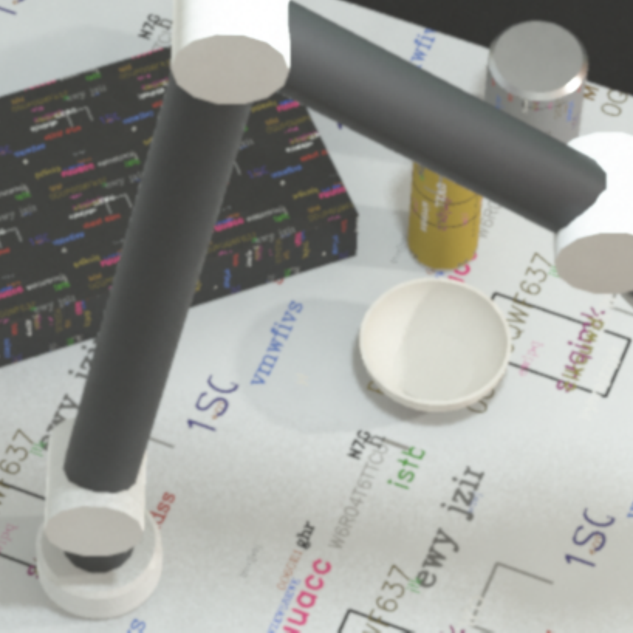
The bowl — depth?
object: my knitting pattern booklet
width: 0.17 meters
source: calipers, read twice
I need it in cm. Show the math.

Actual size: about 10.9 cm
Opposite edges: (361, 344), (511, 344)
Apparent size = 511 - 361 = 150 px
Focal length: about 3920 px
Distance from the camera = focal length * actual size / apparent size = 3920 * 10.9 / 150 = 284.9 cm
